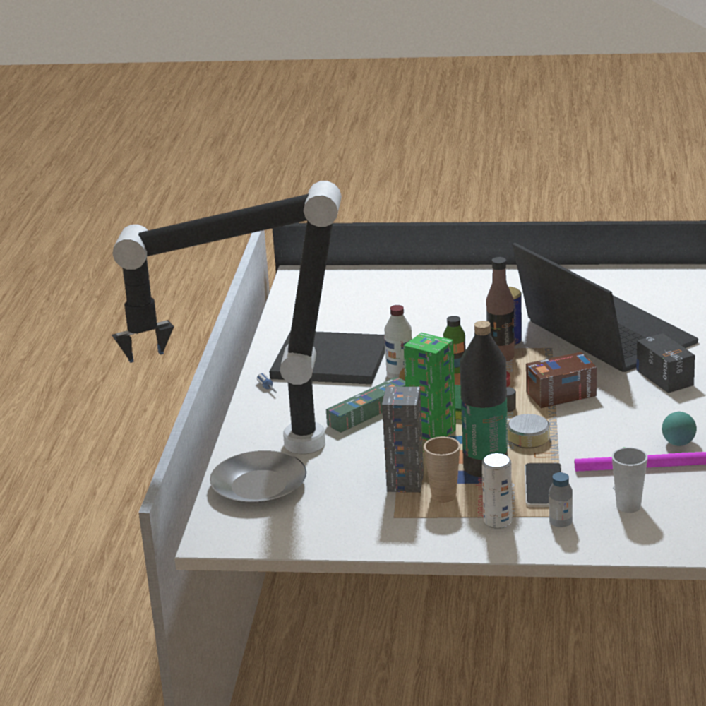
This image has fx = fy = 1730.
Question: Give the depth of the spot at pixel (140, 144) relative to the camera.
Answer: Estimated at 23.1 feet.

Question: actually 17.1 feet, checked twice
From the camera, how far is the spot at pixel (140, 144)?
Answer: 17.1 feet, going by the figure you gave.

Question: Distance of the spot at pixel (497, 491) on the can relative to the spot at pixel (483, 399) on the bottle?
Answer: I get 0.5 feet.

